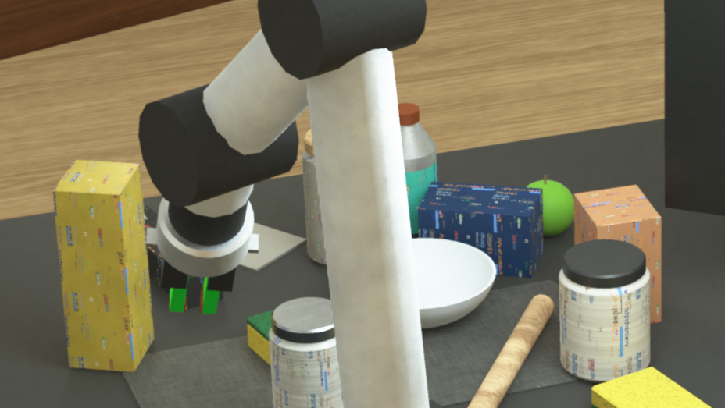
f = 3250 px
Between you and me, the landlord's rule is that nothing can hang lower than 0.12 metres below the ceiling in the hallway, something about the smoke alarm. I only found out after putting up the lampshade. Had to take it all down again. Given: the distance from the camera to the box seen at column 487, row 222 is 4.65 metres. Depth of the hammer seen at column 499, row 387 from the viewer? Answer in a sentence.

The depth of the hammer seen at column 499, row 387 is 4.33 metres.

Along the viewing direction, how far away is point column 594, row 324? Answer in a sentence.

The depth at point column 594, row 324 is 4.34 metres.

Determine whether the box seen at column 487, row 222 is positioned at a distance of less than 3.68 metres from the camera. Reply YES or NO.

NO.

